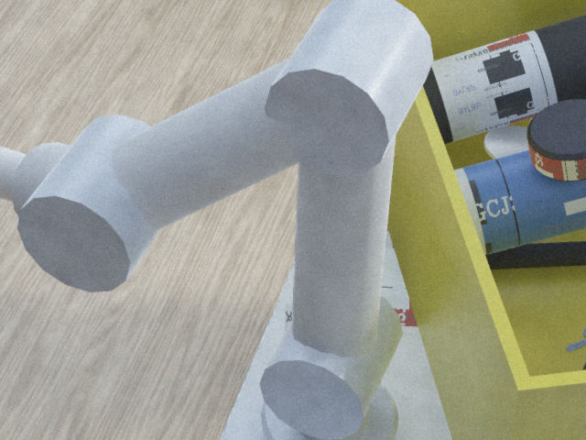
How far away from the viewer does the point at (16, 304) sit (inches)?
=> 99.8 inches
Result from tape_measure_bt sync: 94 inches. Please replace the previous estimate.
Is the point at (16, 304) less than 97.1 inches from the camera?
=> Yes
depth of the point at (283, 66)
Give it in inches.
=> 41.8 inches
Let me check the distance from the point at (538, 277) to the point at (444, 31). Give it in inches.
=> 10.9 inches
